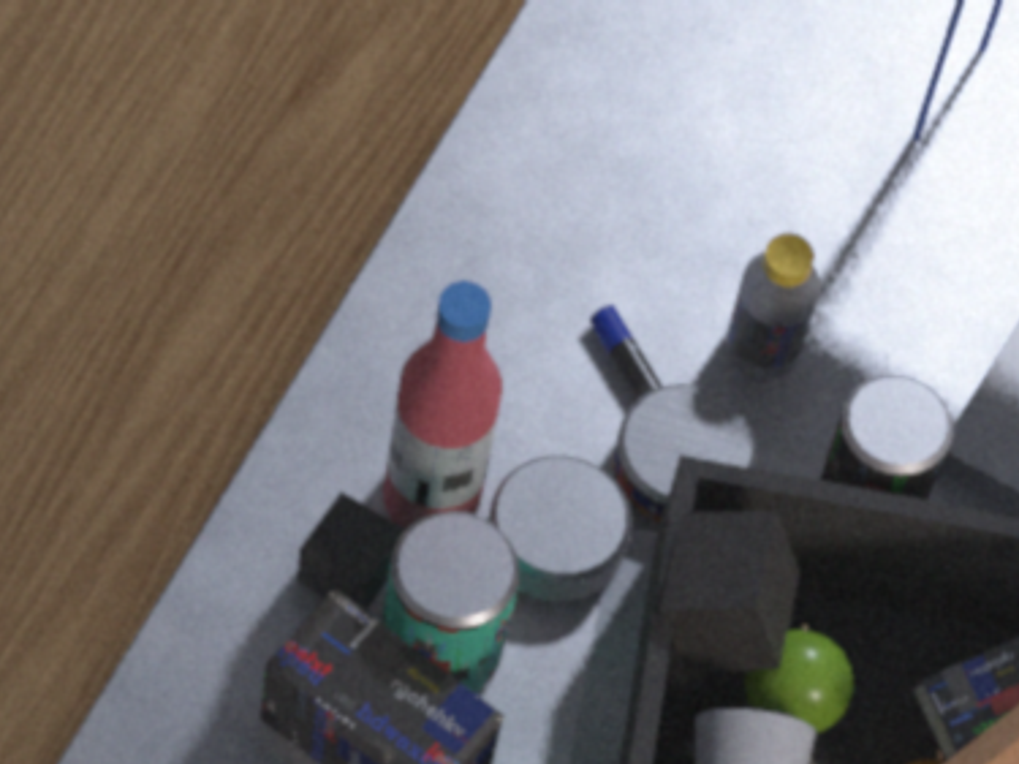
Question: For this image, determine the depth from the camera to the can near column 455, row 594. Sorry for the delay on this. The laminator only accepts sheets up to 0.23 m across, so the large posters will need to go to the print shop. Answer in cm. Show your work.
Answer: Real size ≈ 7.1 cm
Edge pixels: (389, 584), (511, 611)
Size in pixels = √((511 - 389)² + (611 - 584)²) = 125 px
Focal length ≈ 4590 px
Distance = focal length × real size / size in pixels = 4590 × 7.1 / 125 = 260.7 cm
